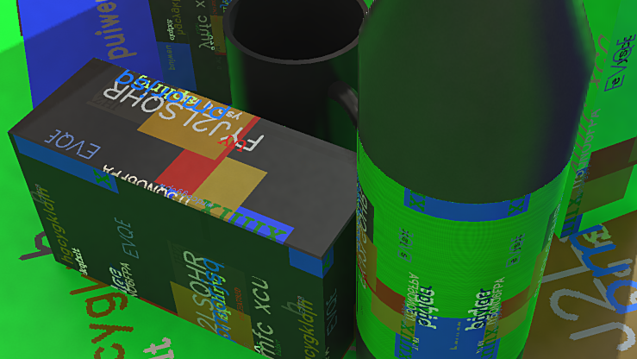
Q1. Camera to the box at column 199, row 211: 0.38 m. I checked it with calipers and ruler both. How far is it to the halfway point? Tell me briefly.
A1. That comes to 0.19 m.

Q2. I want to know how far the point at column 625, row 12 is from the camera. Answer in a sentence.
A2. The depth at the point at column 625, row 12 is 0.381 m.

